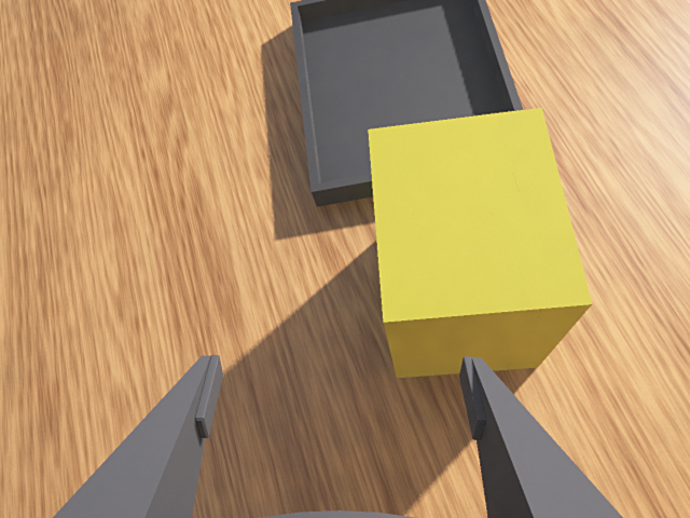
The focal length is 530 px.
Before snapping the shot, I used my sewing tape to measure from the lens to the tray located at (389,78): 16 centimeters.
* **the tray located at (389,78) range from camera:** 16 centimeters
